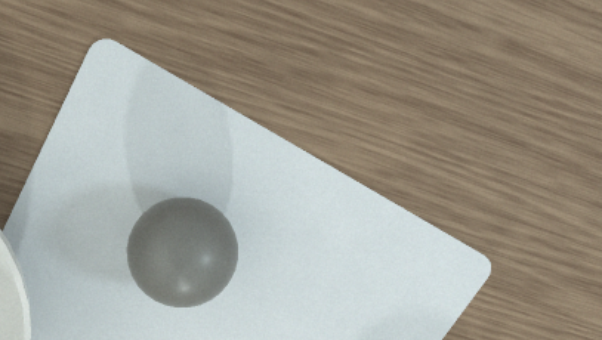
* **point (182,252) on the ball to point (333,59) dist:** 5.1 inches.
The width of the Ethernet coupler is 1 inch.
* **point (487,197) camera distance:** 12.4 inches.
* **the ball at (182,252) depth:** 9.3 inches.
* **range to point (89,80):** 10.6 inches.
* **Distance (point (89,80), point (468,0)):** 7.8 inches.
